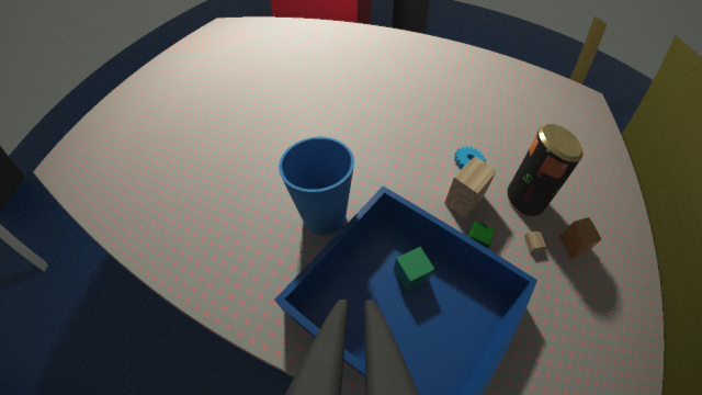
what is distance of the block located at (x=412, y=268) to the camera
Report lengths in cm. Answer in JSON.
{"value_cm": 30}
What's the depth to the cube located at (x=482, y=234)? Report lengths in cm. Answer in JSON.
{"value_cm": 32.9}
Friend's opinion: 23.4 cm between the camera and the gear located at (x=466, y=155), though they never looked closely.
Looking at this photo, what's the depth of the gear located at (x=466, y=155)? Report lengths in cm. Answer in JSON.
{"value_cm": 43.2}
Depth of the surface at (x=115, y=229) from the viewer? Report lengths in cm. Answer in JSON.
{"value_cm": 36.7}
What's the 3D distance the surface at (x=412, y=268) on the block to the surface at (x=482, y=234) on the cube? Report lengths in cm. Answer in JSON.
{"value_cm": 10}
